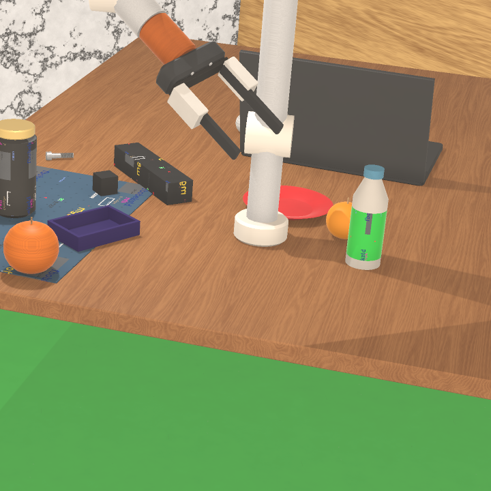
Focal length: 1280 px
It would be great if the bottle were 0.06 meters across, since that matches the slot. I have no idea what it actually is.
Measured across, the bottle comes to 0.05 meters.
